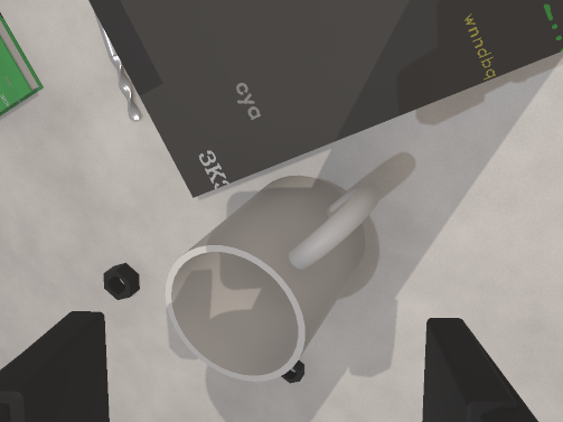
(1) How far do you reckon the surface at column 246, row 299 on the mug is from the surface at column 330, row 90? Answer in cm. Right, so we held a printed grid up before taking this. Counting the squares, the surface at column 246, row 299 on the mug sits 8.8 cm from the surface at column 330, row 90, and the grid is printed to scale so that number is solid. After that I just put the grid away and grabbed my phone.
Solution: 8.8
